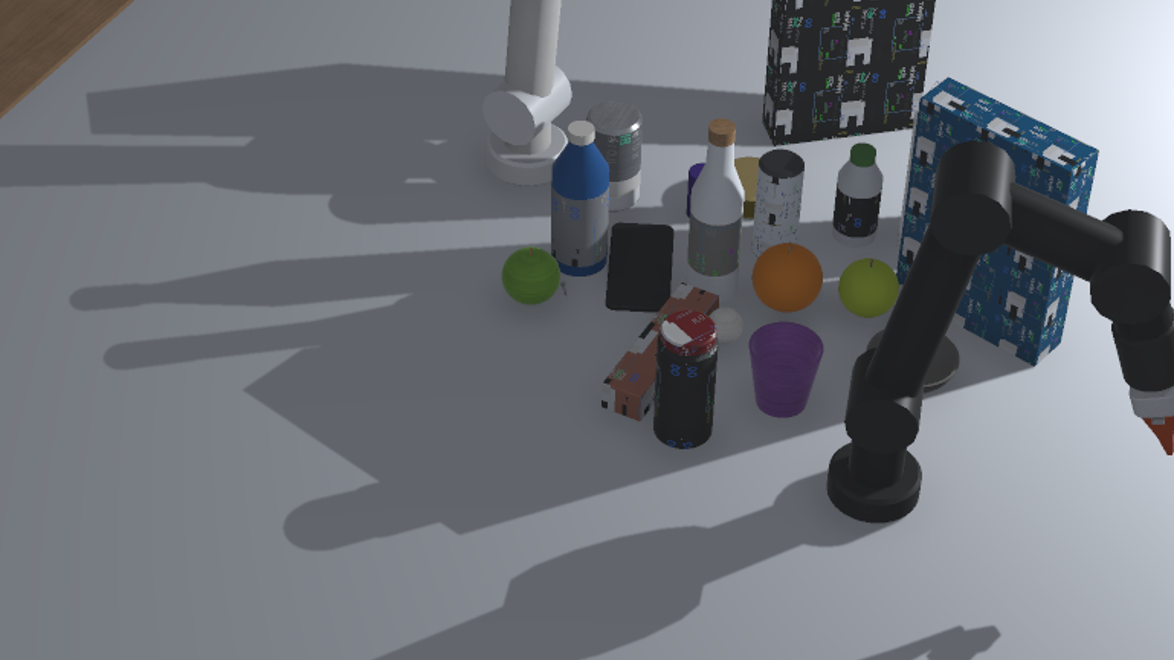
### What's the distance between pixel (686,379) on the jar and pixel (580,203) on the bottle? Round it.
approximately 1 ft

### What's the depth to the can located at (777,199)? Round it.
approximately 9 ft

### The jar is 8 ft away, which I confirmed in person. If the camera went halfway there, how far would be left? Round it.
4 ft

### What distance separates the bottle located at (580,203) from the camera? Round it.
approximately 9 ft

